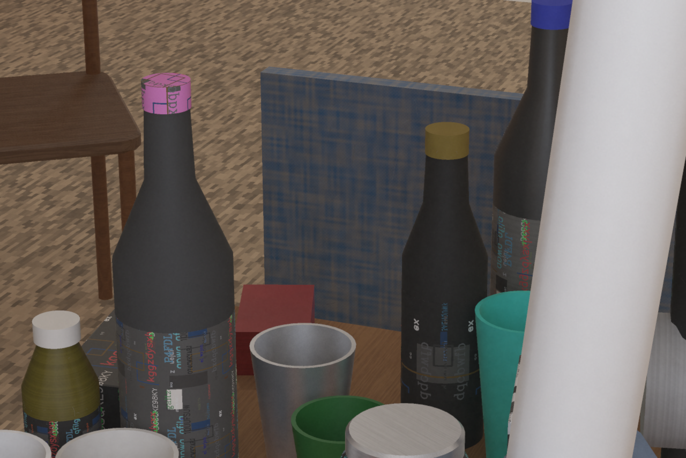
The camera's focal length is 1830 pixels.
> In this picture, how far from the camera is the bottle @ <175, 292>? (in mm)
1116 millimetres.
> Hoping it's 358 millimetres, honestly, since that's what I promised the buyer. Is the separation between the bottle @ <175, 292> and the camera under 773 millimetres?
No.
